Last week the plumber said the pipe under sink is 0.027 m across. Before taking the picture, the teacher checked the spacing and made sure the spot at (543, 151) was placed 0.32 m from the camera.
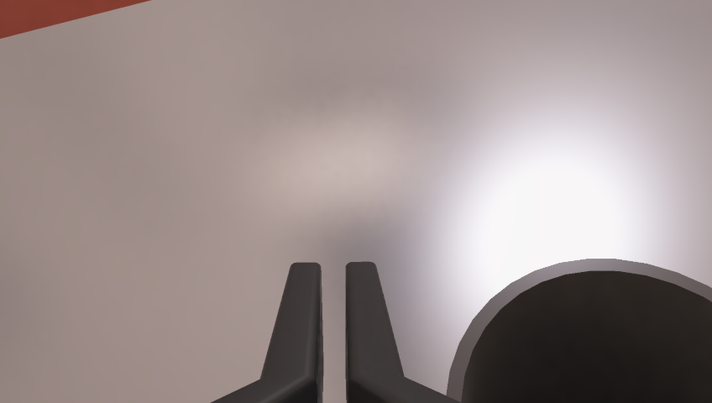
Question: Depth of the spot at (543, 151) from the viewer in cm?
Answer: 32 centimetres.

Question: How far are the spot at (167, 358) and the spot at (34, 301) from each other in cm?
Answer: 8.6 centimetres.

